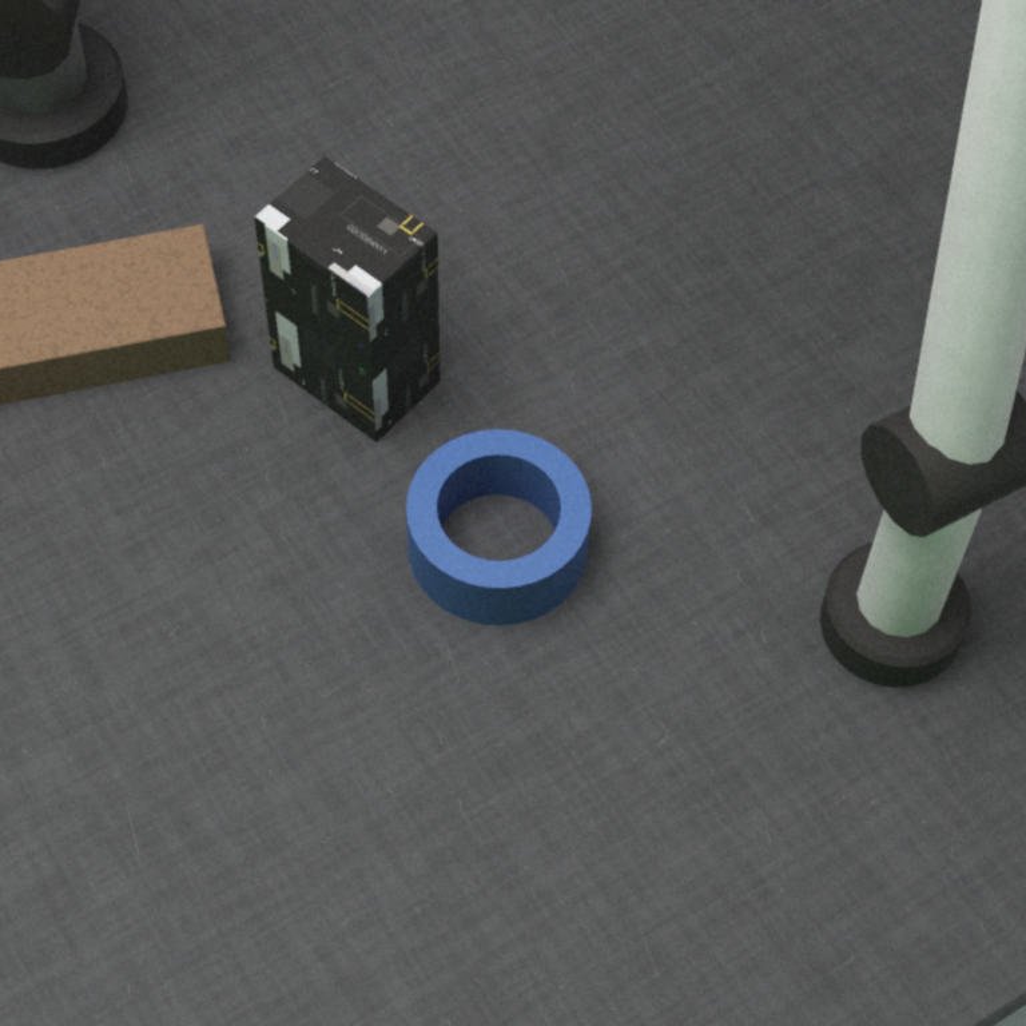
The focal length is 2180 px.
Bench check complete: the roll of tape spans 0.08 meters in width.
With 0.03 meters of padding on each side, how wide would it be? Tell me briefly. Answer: That would be 0.14 meters.
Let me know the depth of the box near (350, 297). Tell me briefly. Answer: In camera coordinates, the box near (350, 297) has a depth of 0.94 meters.
